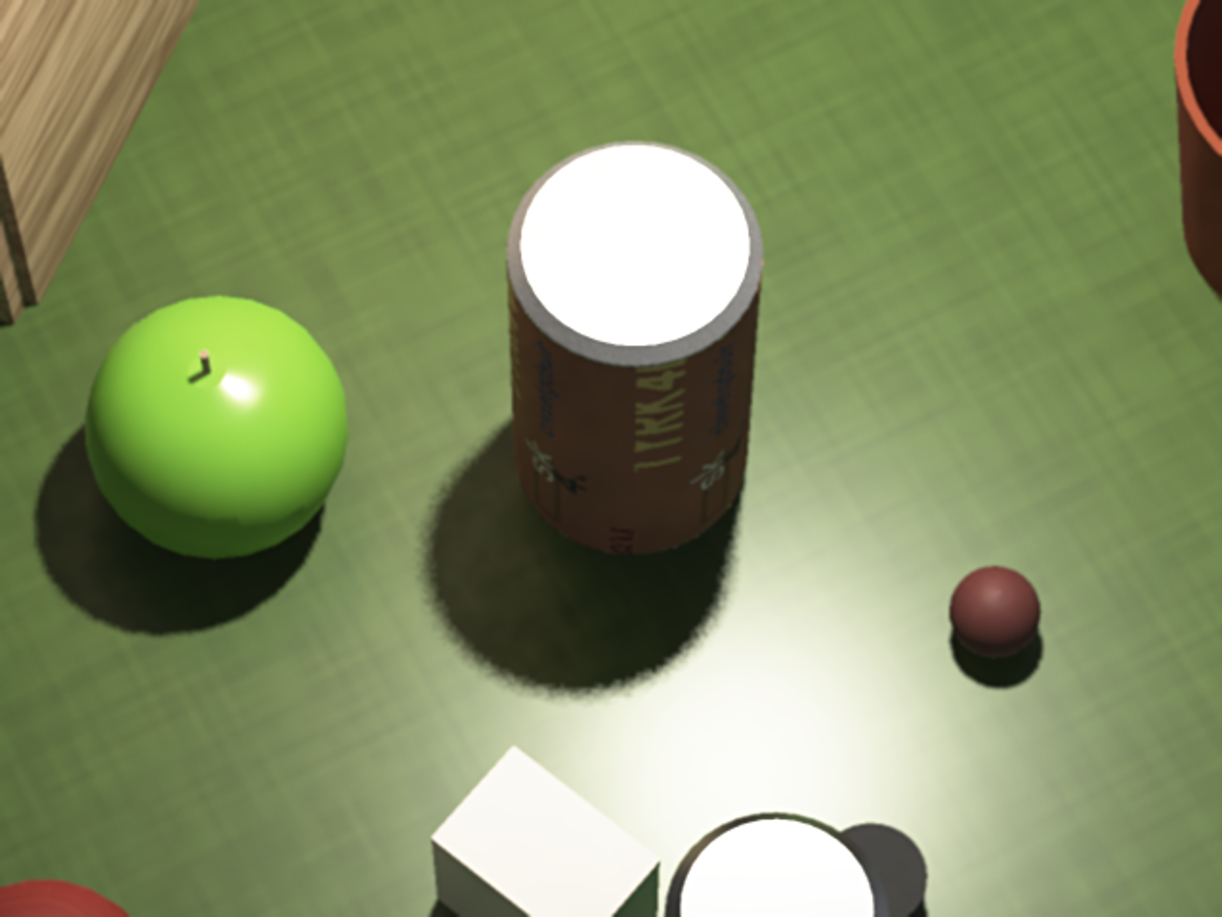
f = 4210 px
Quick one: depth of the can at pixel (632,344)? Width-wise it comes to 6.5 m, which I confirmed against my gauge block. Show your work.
6.5 m can't be right, so I'll go by the picture.
Actual size ≈ 6.5 cm
Opposite edges: (510, 339), (755, 356)
Apparent size = sqrt((755 - 510)^2 + (356 - 339)^2) = 246 px
Distance = focal length * actual size / apparent size = 4210 * 6.5 / 246 = 111.2 cm
